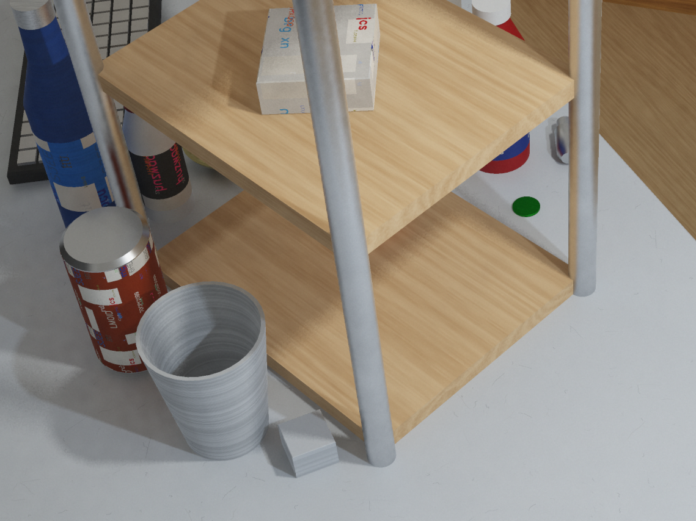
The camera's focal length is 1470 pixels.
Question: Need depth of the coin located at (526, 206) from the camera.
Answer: Depth: 120.4 cm.

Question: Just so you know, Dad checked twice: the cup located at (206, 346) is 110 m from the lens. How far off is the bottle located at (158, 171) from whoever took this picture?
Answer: The depth is 119.5 cm.

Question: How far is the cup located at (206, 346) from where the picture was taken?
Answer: About 106.9 cm, going by the photo. Is 110 m a typo?

